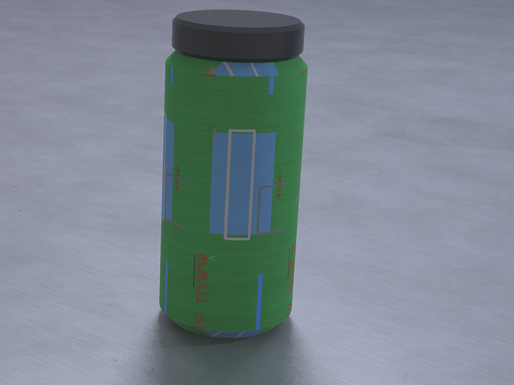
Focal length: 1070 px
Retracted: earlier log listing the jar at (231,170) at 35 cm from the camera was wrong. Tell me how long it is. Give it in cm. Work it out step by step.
Depth ≈ 49.1 cm
Opposite edges: (218, 337), (240, 10)
Span in the image = sqrt((240 - 218)^2 + (337 - 10)^2) = 328 px
Actual span = depth * span in the image / focal length = 49.1 * 328 / 1070 = 15.1 cm
